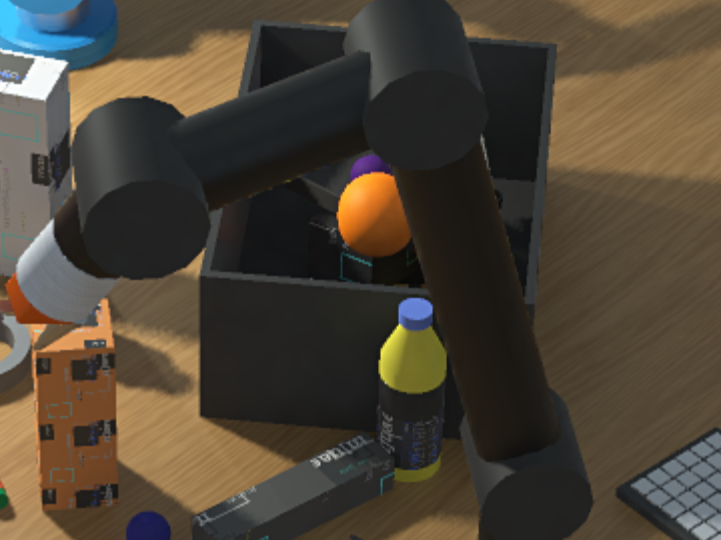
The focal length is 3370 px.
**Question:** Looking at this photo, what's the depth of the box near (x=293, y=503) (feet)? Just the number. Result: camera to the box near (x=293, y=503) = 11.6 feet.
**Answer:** 11.6

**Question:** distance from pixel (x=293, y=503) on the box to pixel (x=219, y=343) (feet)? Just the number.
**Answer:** 0.7

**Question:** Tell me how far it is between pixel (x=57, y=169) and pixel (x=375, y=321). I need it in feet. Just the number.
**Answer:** 1.5

